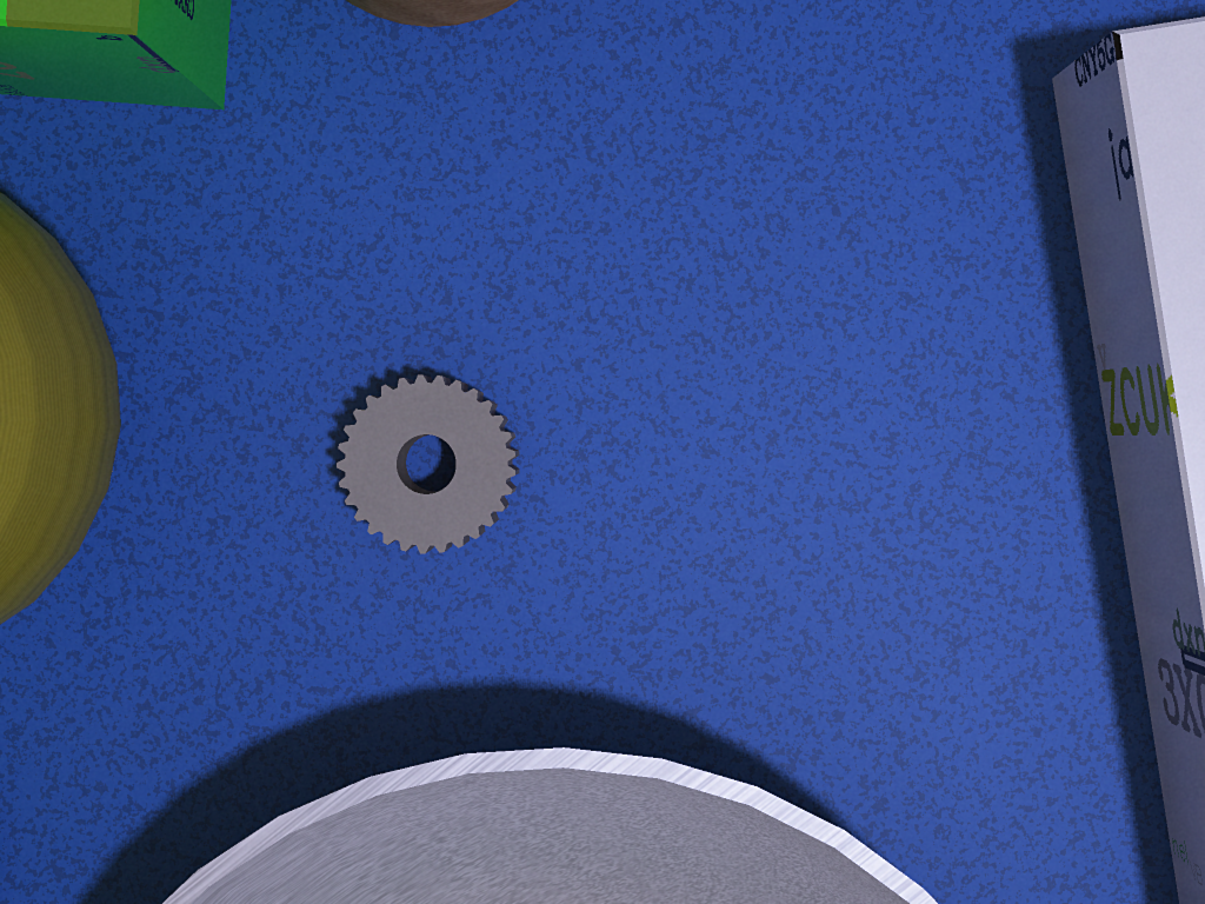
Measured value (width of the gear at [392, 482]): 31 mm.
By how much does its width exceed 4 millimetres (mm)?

27 millimetres

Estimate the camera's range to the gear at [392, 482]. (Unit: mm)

roughly 313 millimetres

